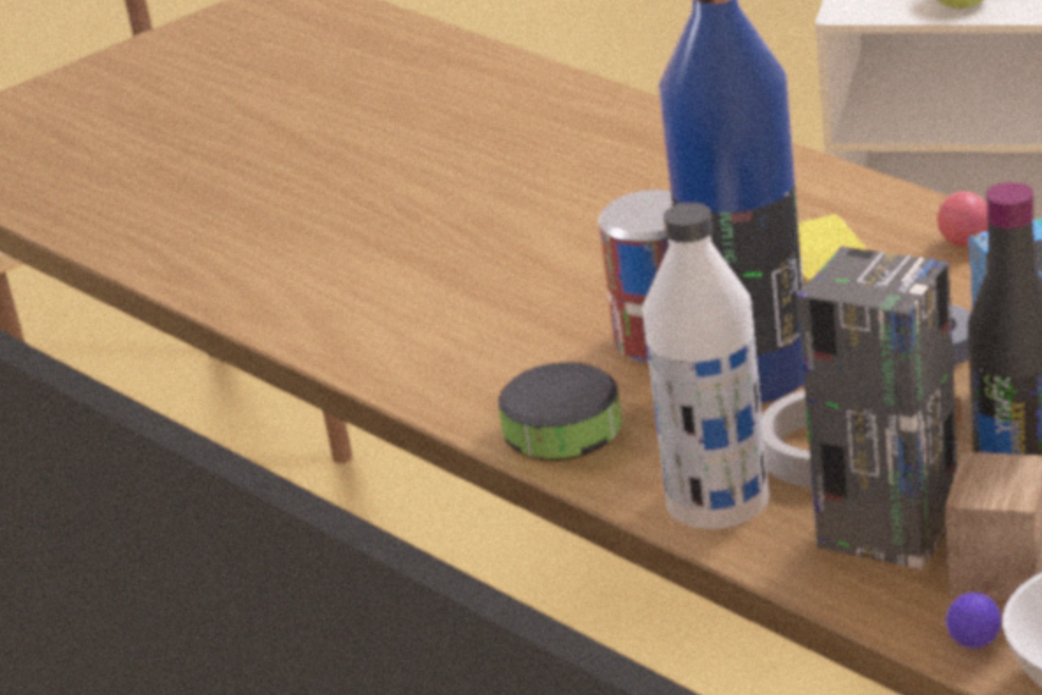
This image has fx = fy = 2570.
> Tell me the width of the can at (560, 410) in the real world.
0.08 metres or so.
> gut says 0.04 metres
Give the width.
I'd put it at 0.08 metres.
